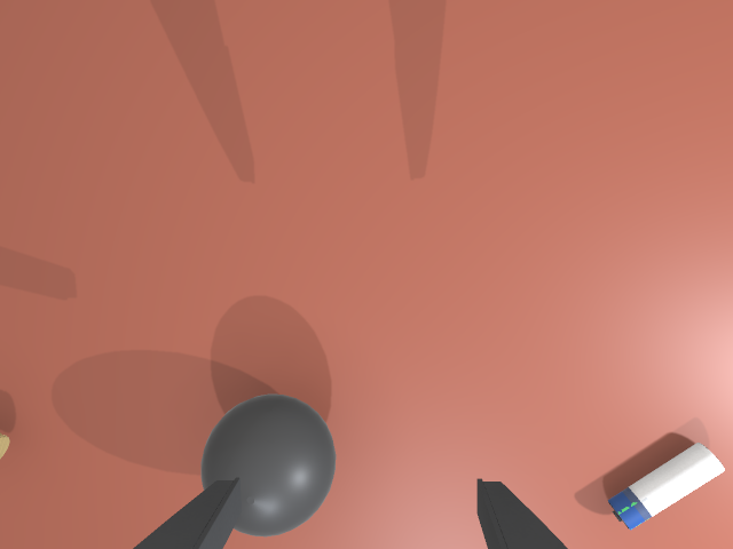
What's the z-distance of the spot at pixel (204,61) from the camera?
213 mm
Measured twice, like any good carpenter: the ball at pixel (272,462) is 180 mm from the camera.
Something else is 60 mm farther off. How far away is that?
240 mm
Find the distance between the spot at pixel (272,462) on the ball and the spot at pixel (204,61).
180 mm
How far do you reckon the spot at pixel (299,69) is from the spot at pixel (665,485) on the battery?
255 mm
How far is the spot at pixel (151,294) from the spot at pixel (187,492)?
104 mm
